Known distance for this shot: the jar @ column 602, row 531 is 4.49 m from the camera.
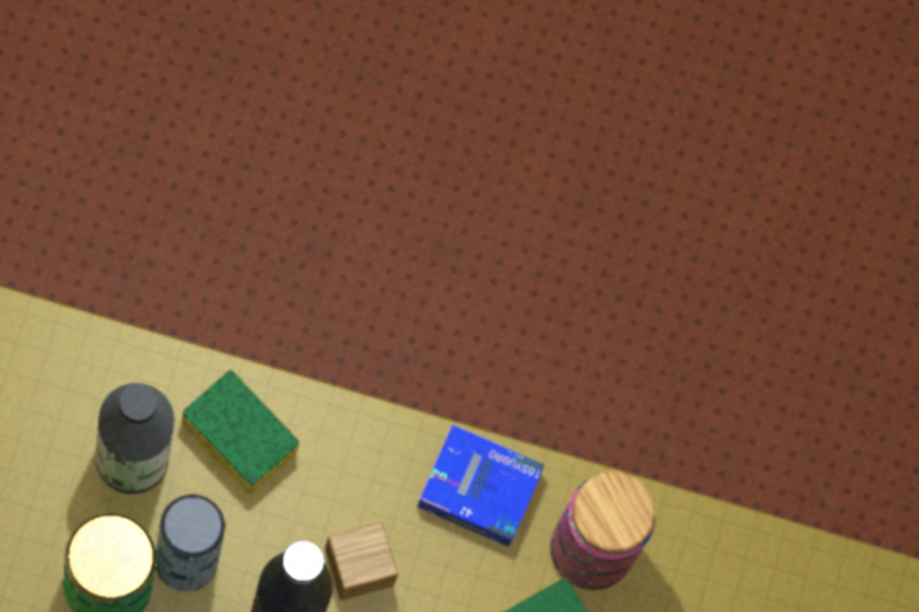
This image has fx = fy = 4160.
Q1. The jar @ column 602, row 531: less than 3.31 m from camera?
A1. no

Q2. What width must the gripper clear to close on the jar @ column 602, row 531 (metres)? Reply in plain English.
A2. 0.09 m

